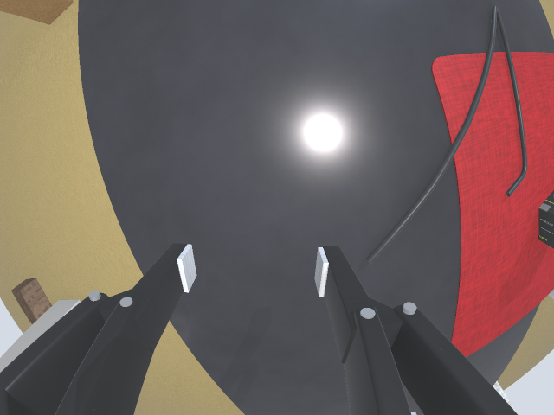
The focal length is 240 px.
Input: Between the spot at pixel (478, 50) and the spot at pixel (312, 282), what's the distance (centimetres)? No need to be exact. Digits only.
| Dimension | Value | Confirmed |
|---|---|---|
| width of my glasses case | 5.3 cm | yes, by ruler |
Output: 24
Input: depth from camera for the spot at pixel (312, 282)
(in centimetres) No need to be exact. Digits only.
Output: 18
